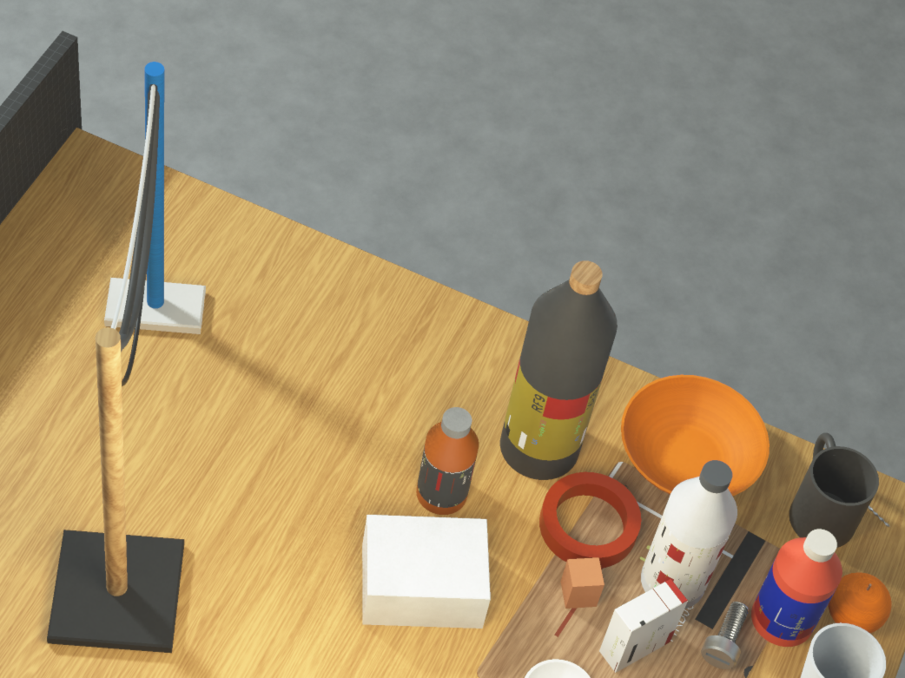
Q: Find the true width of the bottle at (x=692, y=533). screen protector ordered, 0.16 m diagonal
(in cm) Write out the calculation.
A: Depth ~ 203.3 cm
Edge pixels: (662, 518), (725, 543)
Size in pixels = sqrt((725 - 662)**2 + (543 - 518)**2) = 68 px
Focal length ~ 2050 px
True size = depth * size in pixels / focal length = 203.3 * 68 / 2050 = 6.7 cm
